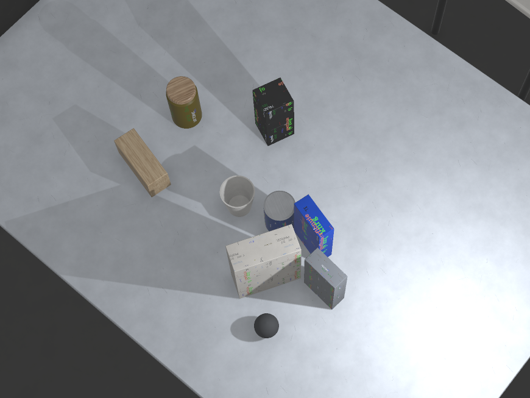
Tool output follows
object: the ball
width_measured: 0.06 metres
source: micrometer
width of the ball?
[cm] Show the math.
Actual span ~ 6.0 cm (given)
No estimate is needed, so the answer is 6.0 cm.
